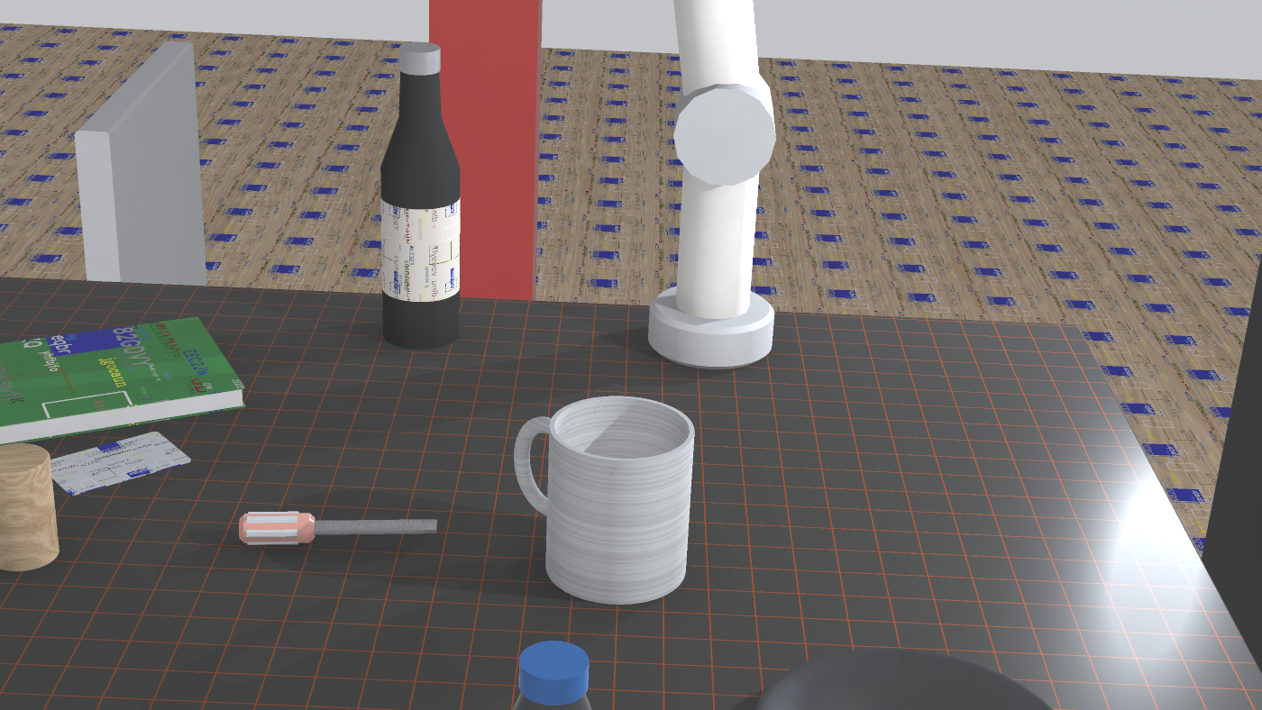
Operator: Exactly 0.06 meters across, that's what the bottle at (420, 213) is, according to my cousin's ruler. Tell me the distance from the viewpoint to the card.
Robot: 1.25 meters
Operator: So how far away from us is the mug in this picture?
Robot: 1.08 meters
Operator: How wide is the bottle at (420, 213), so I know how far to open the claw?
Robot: 0.06 meters
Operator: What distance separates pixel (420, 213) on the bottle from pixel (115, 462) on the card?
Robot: 0.3 meters
